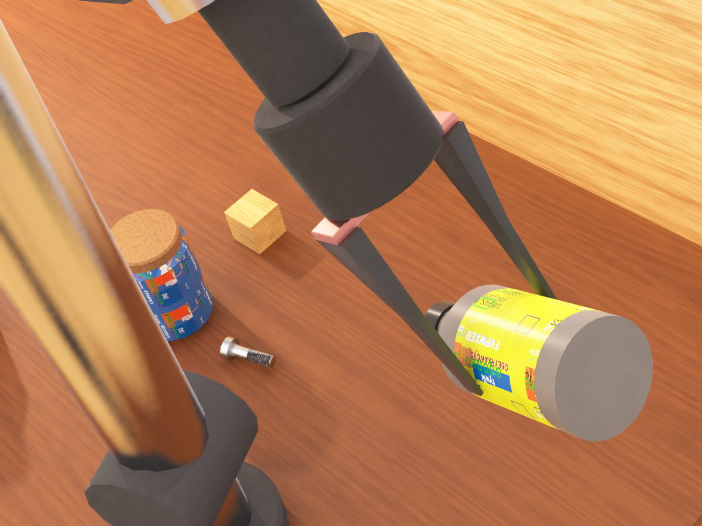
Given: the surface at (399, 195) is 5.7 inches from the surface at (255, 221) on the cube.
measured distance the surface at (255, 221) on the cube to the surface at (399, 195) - 5.7 inches.
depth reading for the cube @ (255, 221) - 40.8 inches.
